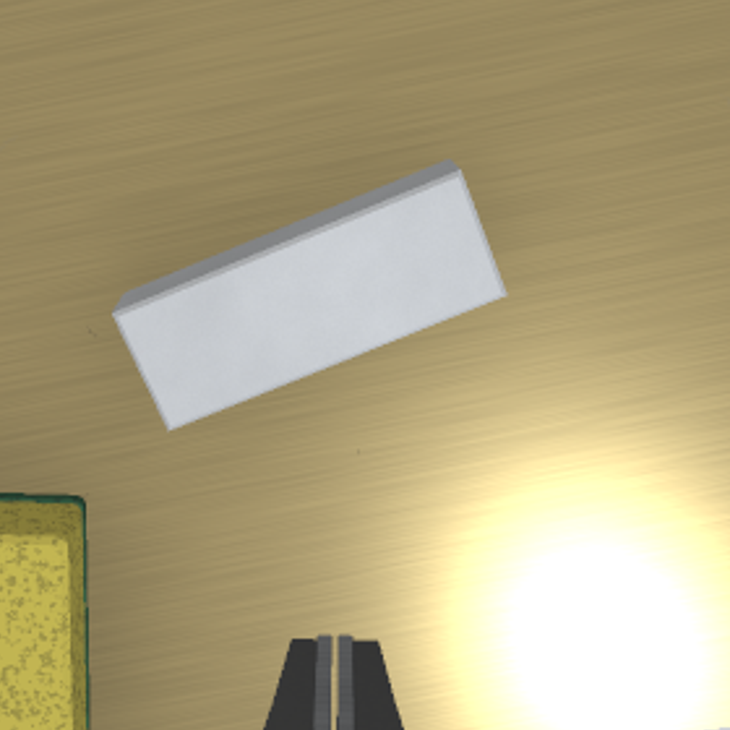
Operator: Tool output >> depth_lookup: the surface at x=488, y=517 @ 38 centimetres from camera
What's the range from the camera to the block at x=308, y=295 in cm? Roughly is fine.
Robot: The depth of the block at x=308, y=295 is 33 centimetres.
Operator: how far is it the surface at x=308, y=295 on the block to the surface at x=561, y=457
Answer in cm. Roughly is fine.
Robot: The Euclidean distance from the surface at x=308, y=295 on the block to the surface at x=561, y=457 measures 10 centimetres.
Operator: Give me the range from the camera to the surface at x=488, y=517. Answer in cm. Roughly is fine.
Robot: In camera coordinates, the surface at x=488, y=517 has a depth of 38 centimetres.
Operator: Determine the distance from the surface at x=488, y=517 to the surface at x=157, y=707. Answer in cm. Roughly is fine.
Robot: The 3D distance between the surface at x=488, y=517 and the surface at x=157, y=707 comes to 13 centimetres.
